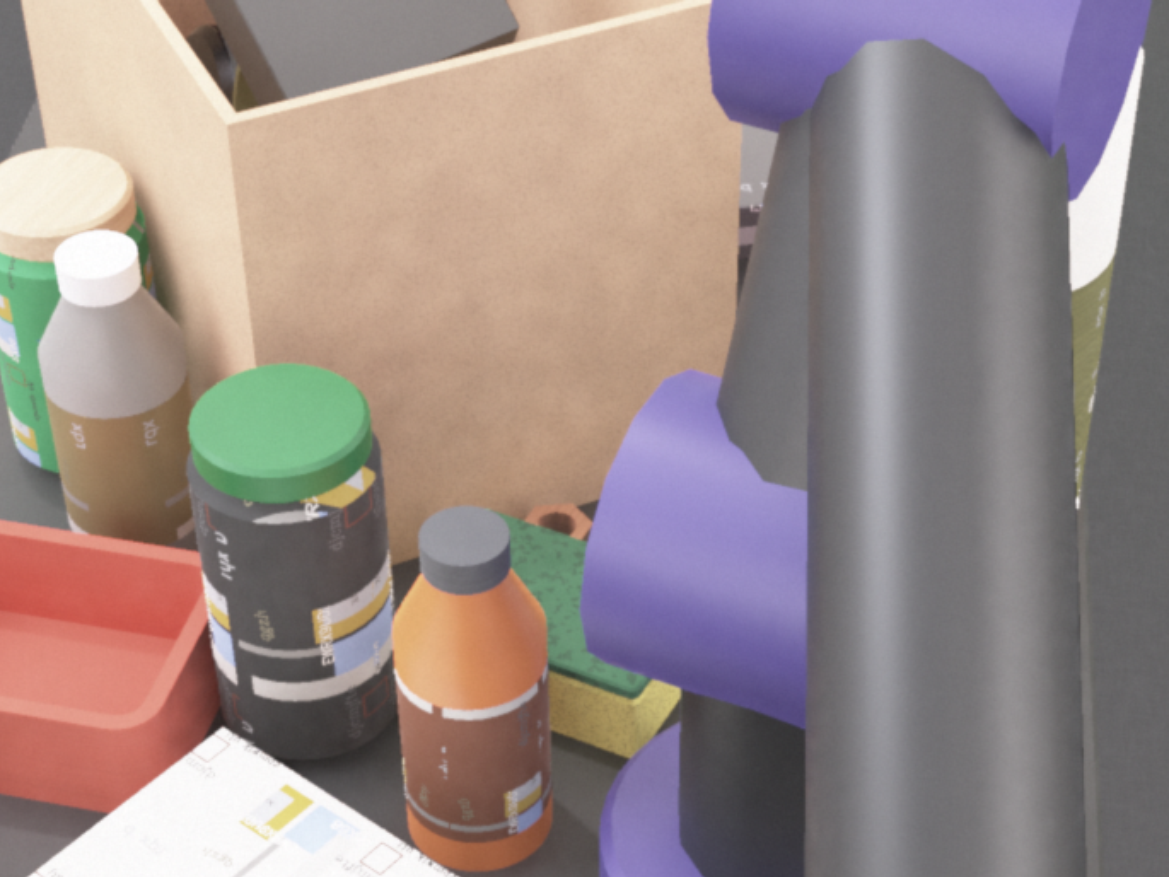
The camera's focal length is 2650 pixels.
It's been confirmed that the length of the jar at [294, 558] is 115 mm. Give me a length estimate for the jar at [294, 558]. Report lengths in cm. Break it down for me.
Real size ≈ 11.5 cm (from the question)
Answer: 11.5 cm
